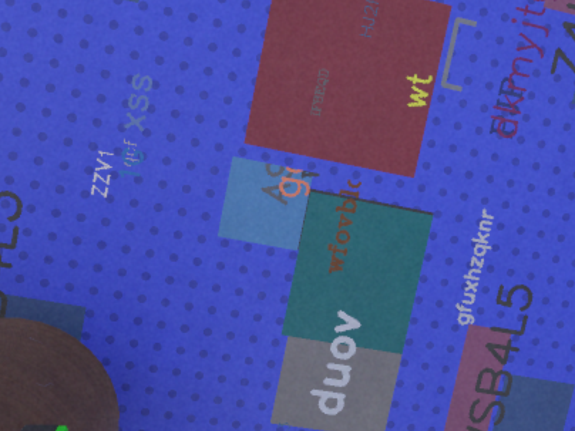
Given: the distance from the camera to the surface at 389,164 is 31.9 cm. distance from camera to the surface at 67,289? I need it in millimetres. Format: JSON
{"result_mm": 319}
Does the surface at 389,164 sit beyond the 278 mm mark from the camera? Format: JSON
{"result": true}
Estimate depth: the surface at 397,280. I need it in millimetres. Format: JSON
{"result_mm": 328}
